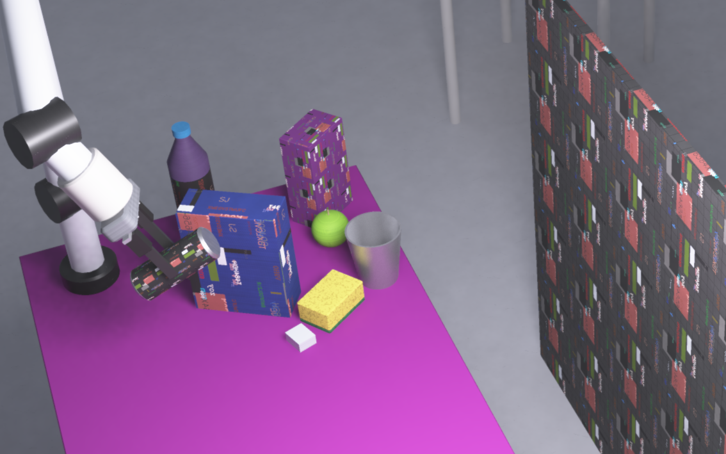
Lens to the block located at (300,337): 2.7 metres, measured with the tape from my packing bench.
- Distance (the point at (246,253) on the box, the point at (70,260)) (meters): 0.36
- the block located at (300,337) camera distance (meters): 2.7
